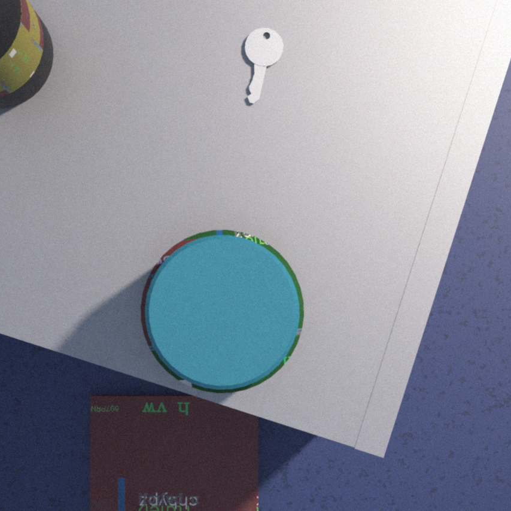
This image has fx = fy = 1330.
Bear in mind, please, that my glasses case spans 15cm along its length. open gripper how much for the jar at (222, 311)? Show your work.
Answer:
Distance ≈ 63.6 cm
Endpoints: (145, 285), (299, 337)
Apparent span = √((299 − 145)² + (337 − 285)²) = 163 px
Actual span = distance × apparent span / focal length = 63.6 × 163 / 1330 = 7.8 cm
